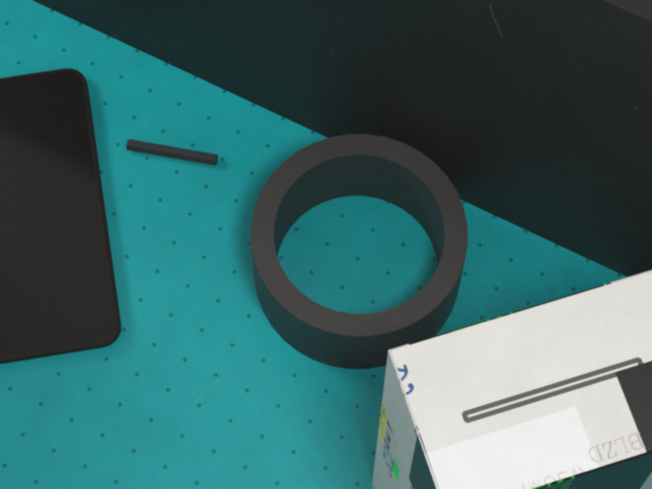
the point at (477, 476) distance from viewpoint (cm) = 62
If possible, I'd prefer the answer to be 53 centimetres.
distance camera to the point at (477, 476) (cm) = 62
